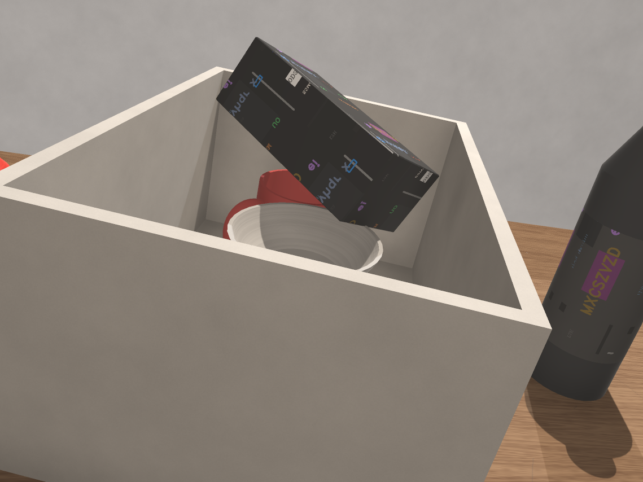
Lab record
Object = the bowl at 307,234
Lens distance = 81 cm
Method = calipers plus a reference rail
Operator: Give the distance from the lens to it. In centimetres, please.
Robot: 81
